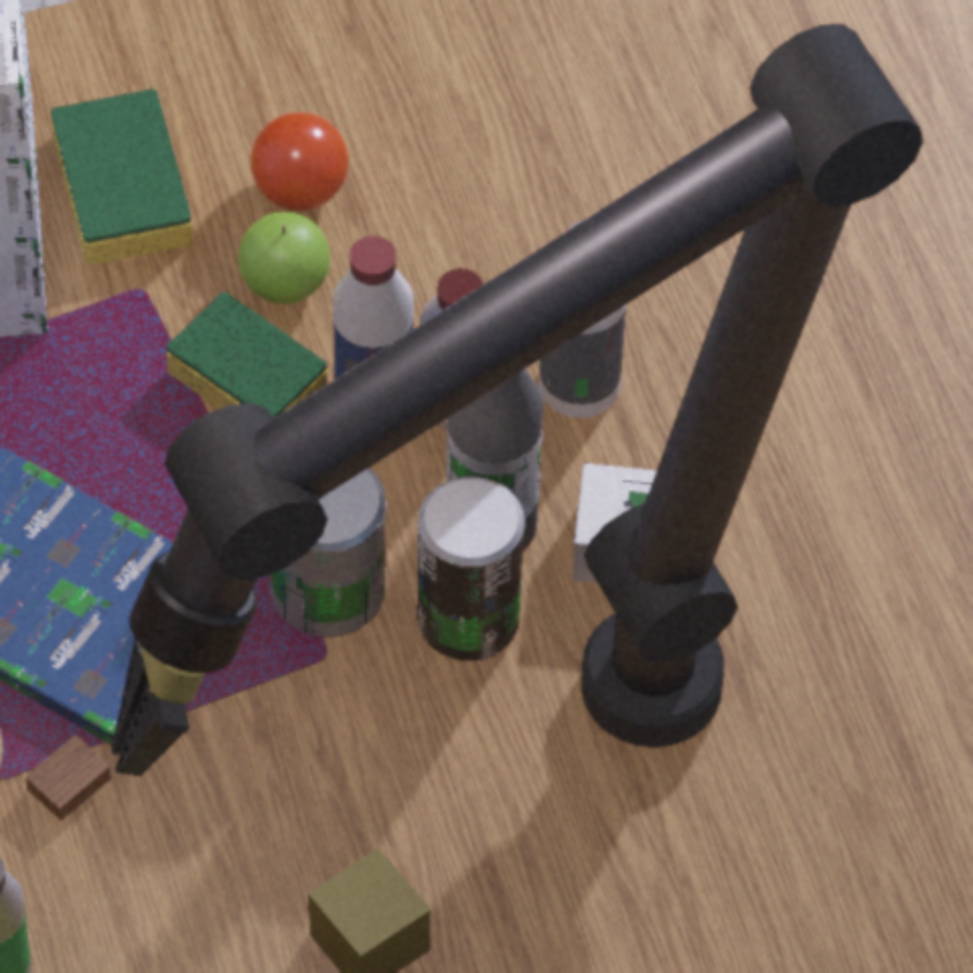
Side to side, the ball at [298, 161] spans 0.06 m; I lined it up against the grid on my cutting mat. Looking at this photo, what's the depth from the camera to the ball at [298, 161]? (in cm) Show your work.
Physical span ≈ 6.0 cm (your figure)
Edges: (252, 161), (347, 161)
Apparent span = 347 − 252 = 95 px
Focal length ≈ 5100 px
Distance = focal length × physical span ÷ apparent span = 5100 × 6.0 ÷ 95 = 322.1 cm
